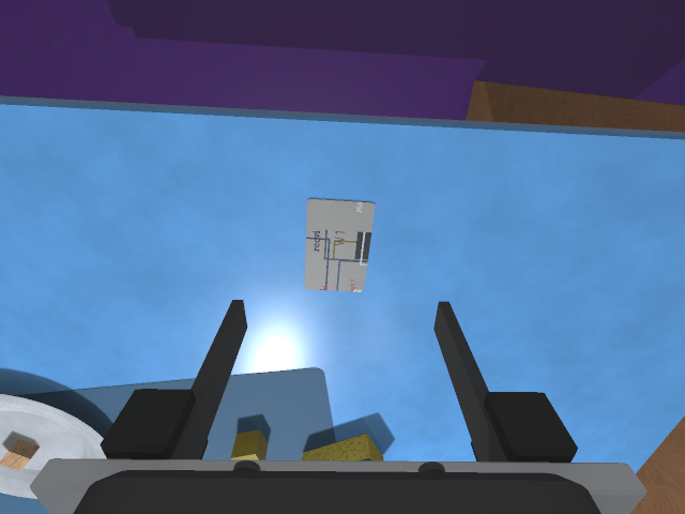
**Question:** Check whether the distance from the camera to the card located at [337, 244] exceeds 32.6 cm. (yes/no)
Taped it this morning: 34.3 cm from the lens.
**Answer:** yes

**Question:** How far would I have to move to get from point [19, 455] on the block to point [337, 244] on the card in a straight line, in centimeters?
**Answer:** Straight line: 52.1 cm.

